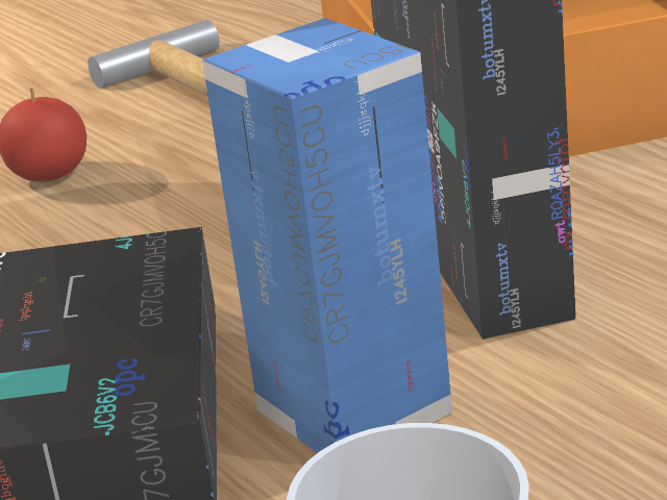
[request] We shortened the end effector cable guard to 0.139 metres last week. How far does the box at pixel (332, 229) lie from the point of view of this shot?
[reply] Around 0.7 metres.
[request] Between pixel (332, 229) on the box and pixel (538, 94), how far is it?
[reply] Around 0.154 metres.
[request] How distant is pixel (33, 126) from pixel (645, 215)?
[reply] Around 0.42 metres.
